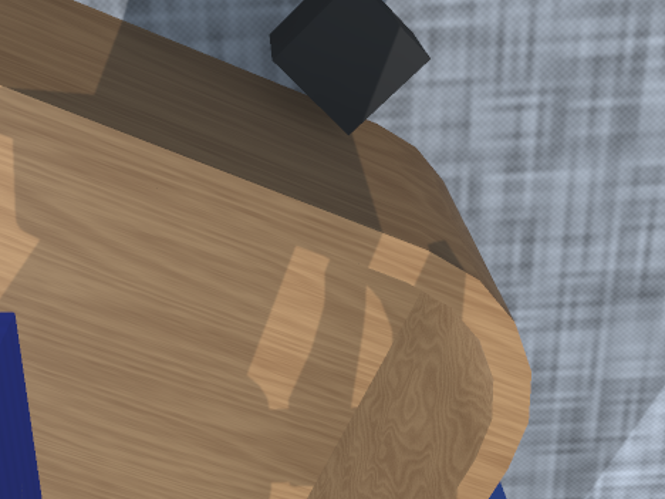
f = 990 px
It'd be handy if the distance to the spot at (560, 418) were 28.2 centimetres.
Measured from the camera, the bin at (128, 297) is 26.7 centimetres away.
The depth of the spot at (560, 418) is 29.9 centimetres.
